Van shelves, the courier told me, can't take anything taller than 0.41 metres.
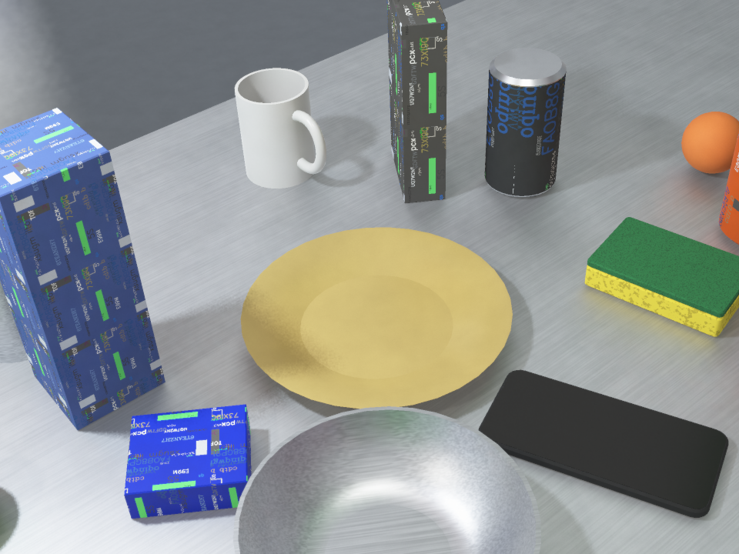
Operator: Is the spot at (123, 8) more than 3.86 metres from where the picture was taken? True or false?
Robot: False.
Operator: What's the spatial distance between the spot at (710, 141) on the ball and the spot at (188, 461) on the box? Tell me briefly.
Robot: Around 0.55 metres, point to point.
